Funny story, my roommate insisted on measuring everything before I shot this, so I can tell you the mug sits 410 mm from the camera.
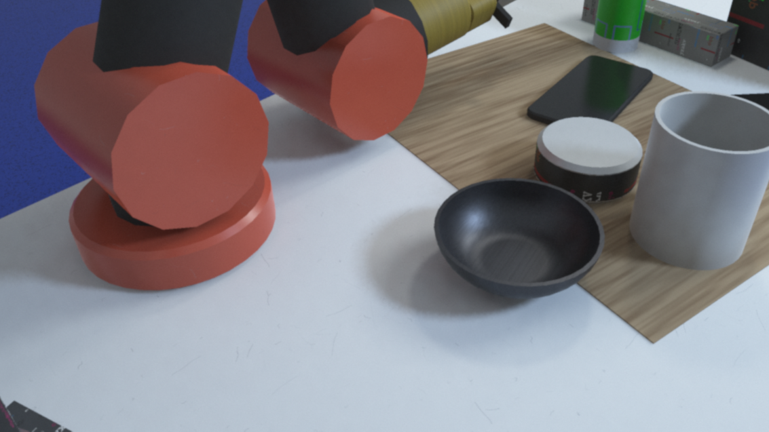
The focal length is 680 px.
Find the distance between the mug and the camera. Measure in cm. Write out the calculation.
Depth = 41.0 cm (from the question)
So the depth is 41.0 cm.
